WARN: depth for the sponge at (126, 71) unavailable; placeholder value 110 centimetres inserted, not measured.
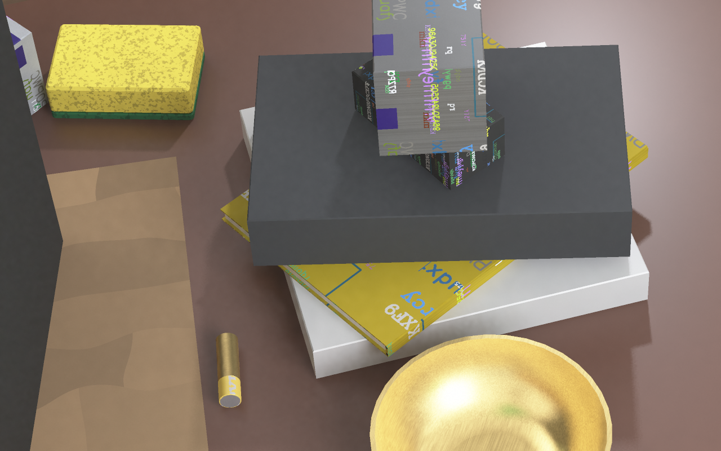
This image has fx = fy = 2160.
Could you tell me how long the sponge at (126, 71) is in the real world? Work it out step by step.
Depth ≈ 154.0 cm
Edge pixels: (50, 71), (202, 72)
Size in pixels = √((202 − 50)² + (72 − 71)²) = 152 px
Actual size = depth × size in pixels ÷ focal length = 154.0 × 152 ÷ 2160 = 10.8 cm
